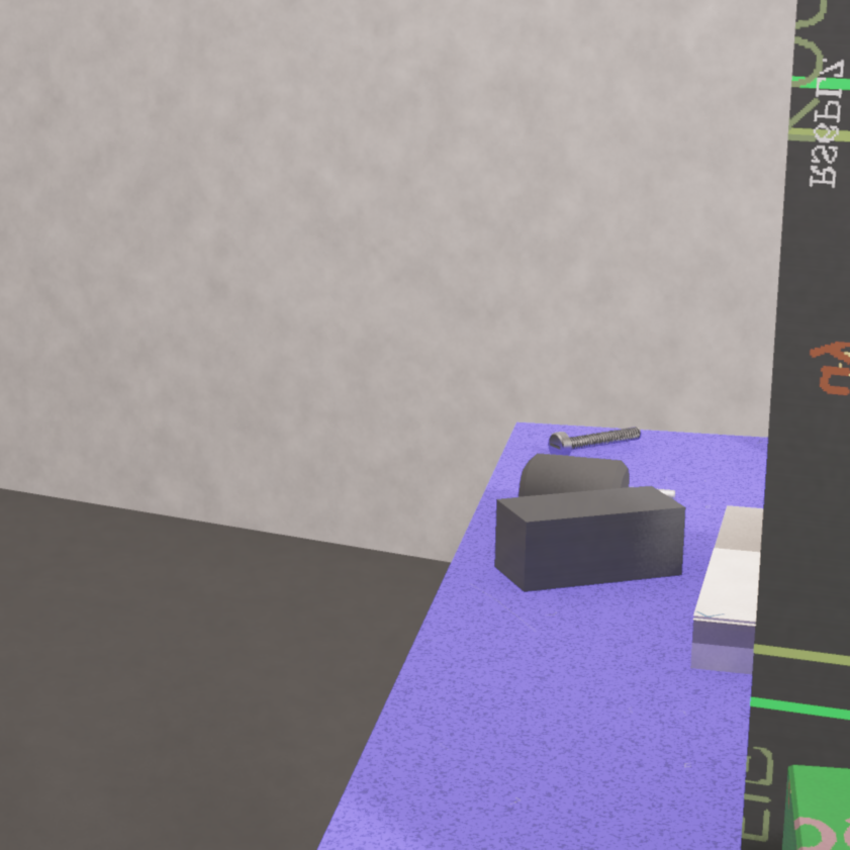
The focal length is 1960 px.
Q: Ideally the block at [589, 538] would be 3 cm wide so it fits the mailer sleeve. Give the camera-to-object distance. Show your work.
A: Actual span ≈ 3.4 cm
Endpoints: (586, 492), (594, 584)
Apparent span = √((594 - 586)² + (584 - 492)²) = 92 px
Depth = focal length × actual span / apparent span = 1960 × 3.4 / 92 = 72.4 cm
